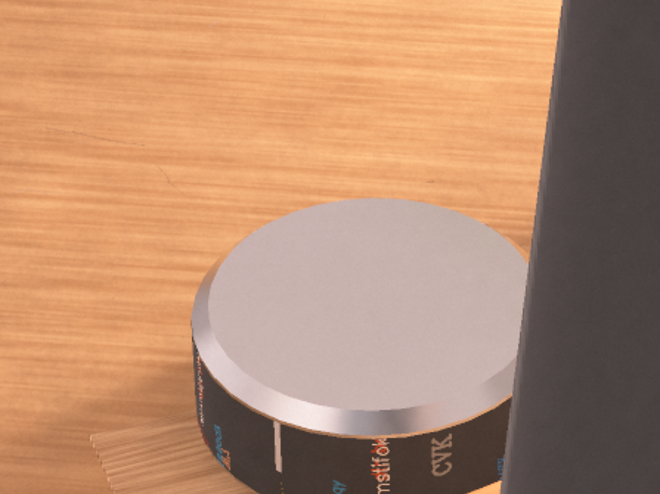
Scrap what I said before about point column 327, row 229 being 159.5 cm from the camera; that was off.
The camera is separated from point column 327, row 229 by 100.2 cm.
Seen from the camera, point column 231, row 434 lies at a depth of 97.2 cm.
